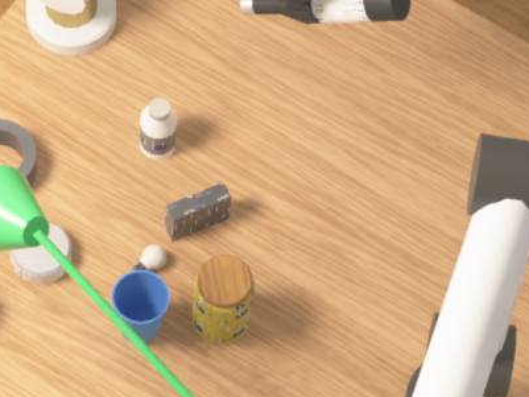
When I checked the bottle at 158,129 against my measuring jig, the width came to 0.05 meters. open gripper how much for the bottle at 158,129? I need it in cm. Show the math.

Real size = 5.0 cm (from the question)
There's nothing to calculate: the width is 5.0 cm.
